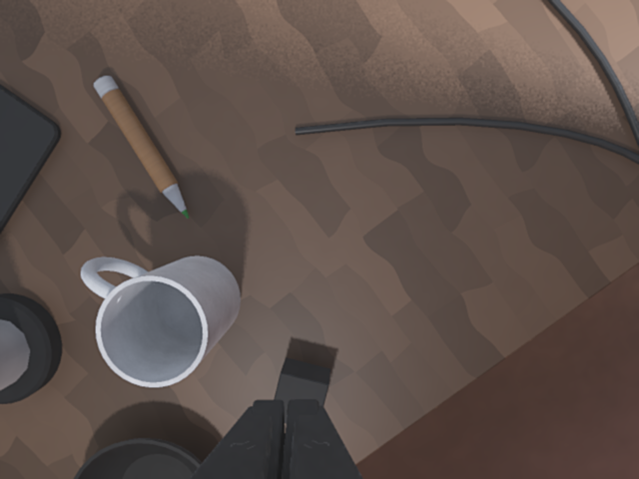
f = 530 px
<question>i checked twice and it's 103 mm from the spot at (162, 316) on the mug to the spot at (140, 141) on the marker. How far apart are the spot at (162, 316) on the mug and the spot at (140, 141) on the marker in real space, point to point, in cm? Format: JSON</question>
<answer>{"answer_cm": 10.3}</answer>
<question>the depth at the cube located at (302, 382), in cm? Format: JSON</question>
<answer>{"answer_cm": 29}</answer>
